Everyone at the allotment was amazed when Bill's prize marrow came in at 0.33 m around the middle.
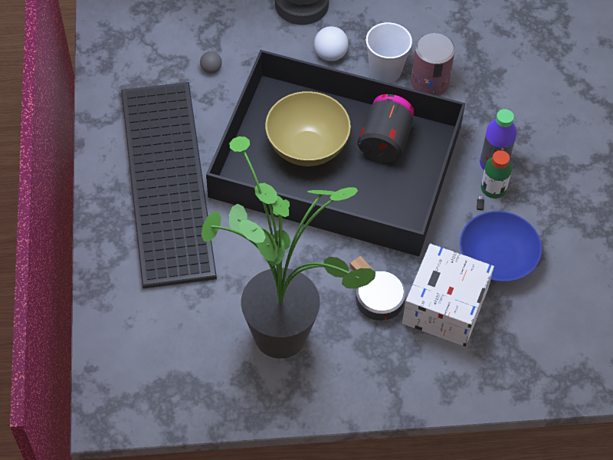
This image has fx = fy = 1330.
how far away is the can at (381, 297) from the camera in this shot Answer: I'd estimate 2.29 m.
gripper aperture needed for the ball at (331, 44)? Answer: About 0.06 m across.
